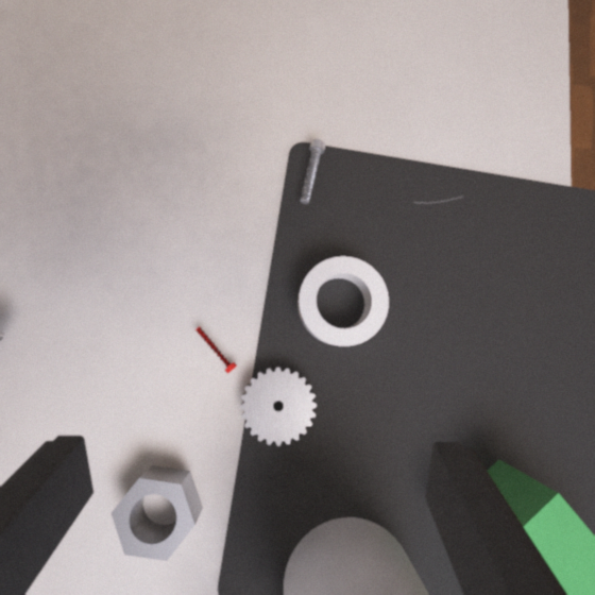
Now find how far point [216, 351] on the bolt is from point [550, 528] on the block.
about 18.9 cm
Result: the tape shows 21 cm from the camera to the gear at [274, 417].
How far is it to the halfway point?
10.5 cm
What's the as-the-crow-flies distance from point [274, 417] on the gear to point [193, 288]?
about 9.1 cm
